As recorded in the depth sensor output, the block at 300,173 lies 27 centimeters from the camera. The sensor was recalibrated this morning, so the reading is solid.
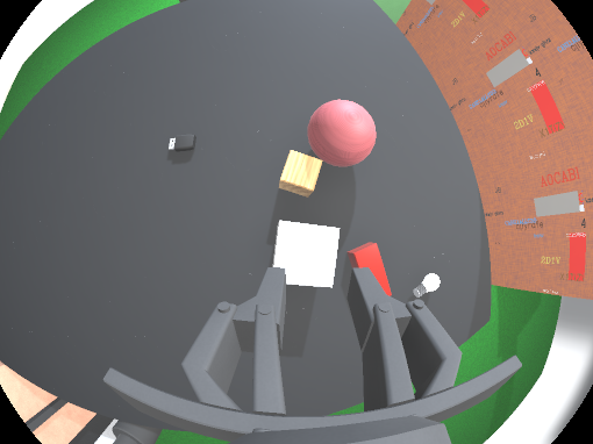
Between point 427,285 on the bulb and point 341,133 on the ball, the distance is 28.7 centimeters.
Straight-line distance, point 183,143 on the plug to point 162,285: 22.9 centimeters.
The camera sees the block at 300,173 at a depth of 27 centimeters.
